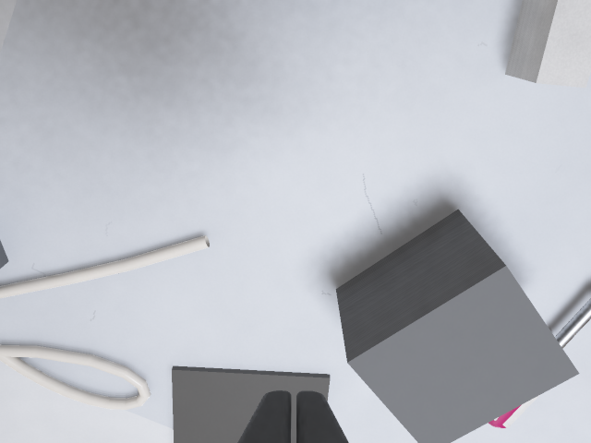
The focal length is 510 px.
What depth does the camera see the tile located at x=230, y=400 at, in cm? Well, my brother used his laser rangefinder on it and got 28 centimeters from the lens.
28 centimetres
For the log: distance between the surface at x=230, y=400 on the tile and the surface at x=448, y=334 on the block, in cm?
about 13.7 centimetres
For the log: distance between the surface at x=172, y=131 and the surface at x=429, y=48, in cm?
about 11.7 centimetres
